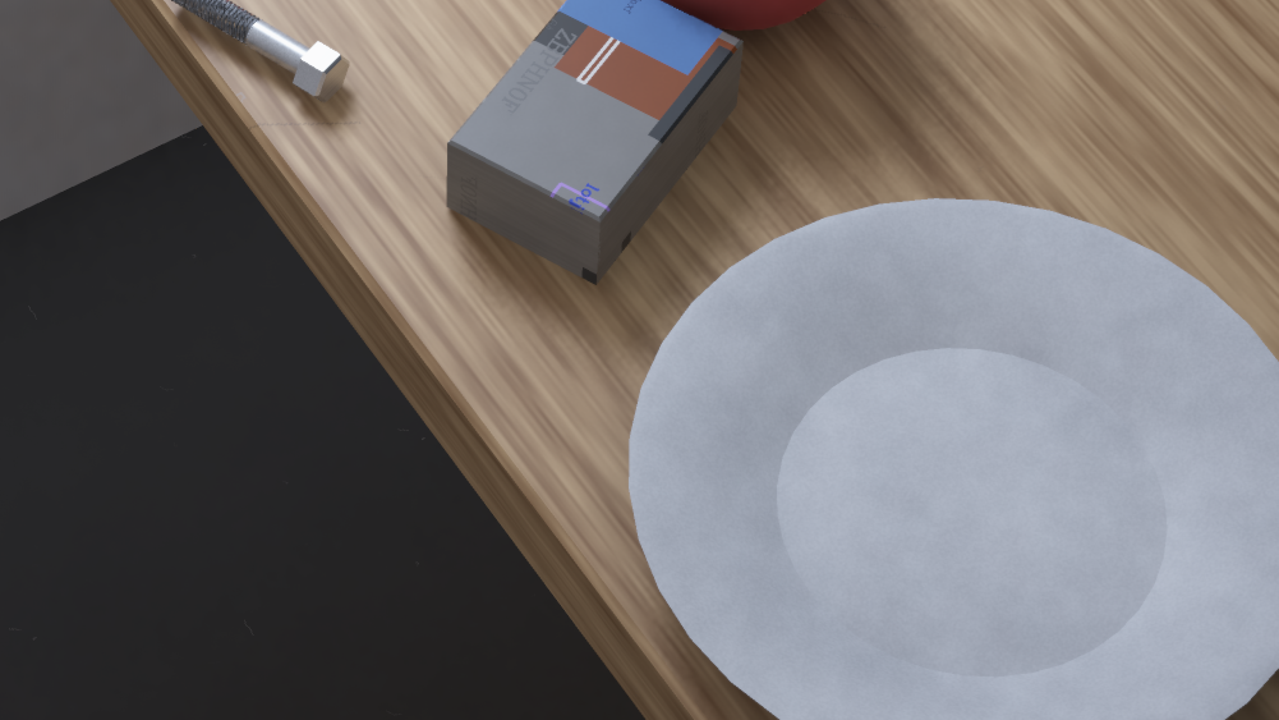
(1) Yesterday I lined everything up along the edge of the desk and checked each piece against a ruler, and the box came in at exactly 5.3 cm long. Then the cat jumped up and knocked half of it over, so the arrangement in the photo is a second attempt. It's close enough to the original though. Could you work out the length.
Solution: 5.3 cm
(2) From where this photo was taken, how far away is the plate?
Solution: 65.3 cm
